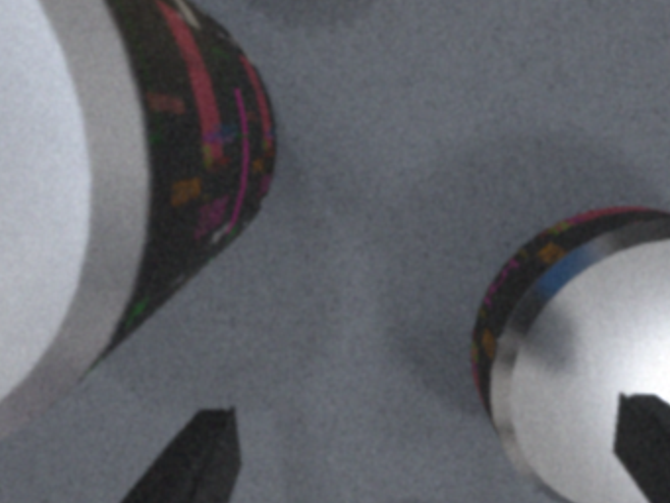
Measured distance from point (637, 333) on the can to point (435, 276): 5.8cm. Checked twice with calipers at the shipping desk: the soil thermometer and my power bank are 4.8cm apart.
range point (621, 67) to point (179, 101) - 13.3cm
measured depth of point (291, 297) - 17.3cm
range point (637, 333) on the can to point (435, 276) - 5.8cm
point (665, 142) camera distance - 16cm
